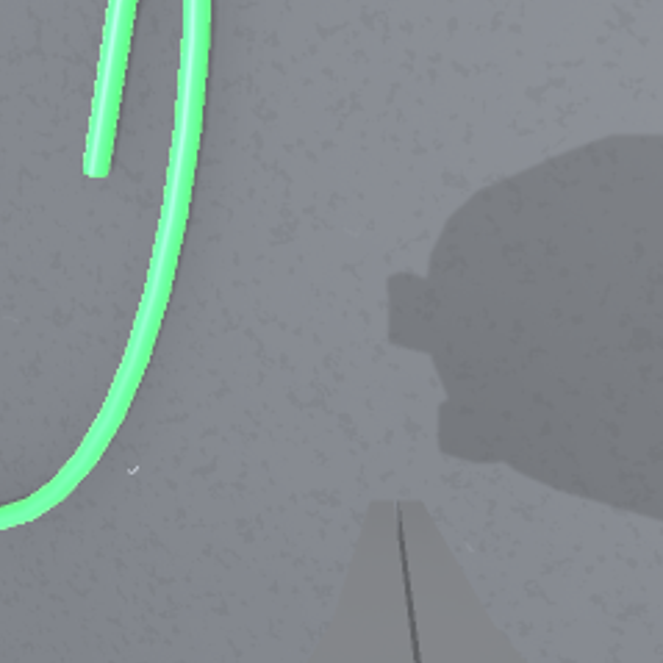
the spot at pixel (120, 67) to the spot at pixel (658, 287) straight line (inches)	4.3
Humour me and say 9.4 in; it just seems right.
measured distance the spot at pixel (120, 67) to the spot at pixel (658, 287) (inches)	4.3
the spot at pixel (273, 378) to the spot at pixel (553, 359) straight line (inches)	2.3
